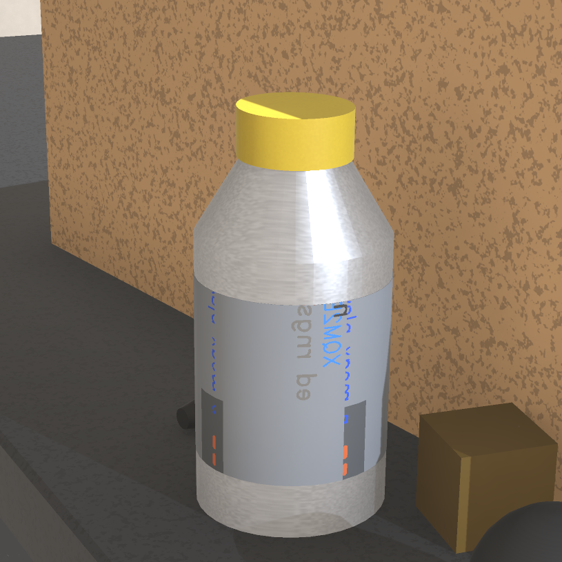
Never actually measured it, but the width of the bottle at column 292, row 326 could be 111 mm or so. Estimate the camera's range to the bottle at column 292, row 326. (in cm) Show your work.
Actual span: about 5.1 cm
Edges: (194, 315), (391, 315)
Apparent span = 391 - 194 = 197 px
Focal length: about 1520 px
Distance from the camera = focal length * actual span / apparent span = 1520 * 5.1 / 197 = 39.4 cm
